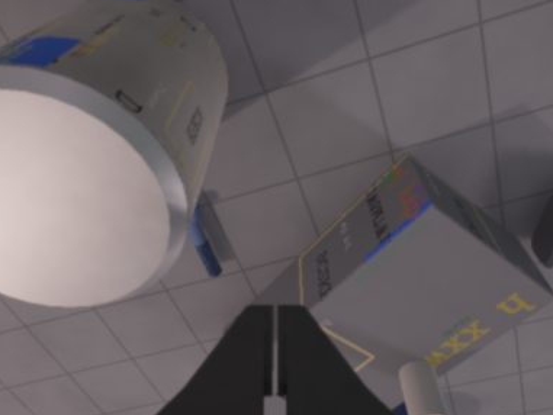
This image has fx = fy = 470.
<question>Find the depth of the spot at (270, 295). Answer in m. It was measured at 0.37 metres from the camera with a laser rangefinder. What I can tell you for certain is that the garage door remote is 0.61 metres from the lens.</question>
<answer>0.37</answer>
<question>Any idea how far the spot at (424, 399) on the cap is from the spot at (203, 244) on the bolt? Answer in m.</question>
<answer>0.18</answer>
